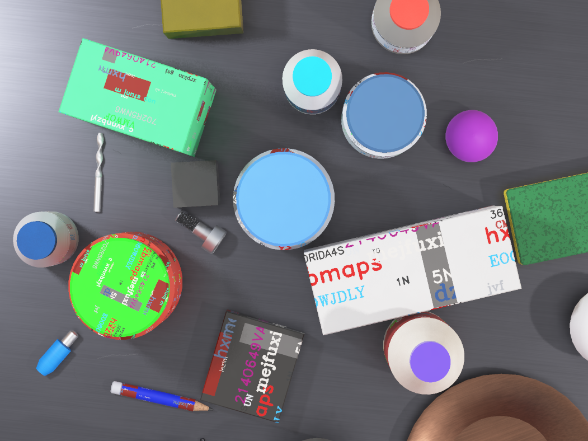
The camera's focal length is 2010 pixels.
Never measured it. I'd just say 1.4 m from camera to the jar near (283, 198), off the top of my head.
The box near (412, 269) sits 1.6 m from the camera.
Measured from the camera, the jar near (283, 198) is 1.6 m away.
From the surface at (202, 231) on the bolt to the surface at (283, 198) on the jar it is 0.1 m.
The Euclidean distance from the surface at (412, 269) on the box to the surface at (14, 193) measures 0.3 m.
